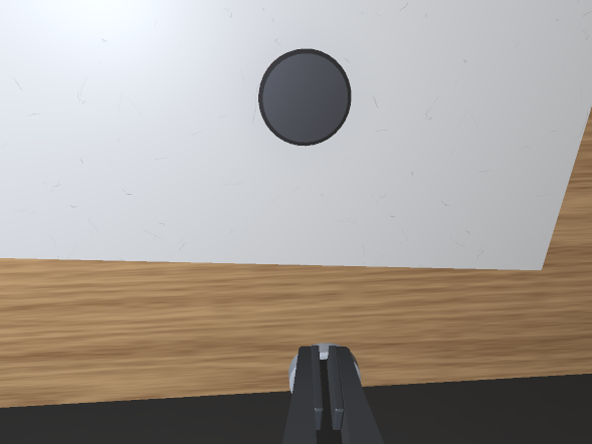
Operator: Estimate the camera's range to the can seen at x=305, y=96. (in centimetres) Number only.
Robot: 38
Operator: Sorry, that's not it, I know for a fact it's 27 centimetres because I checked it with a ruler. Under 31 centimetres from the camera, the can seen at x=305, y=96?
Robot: yes
